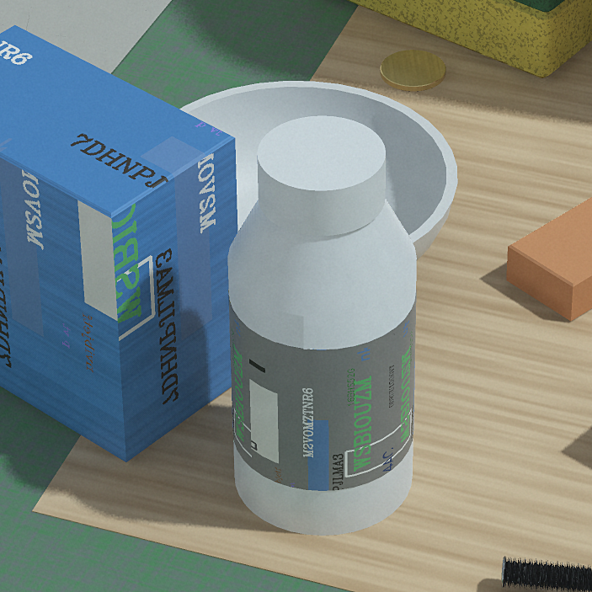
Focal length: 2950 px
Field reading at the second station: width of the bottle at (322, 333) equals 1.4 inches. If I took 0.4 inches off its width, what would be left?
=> 1 inch
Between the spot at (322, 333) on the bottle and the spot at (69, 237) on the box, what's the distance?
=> 2.3 inches
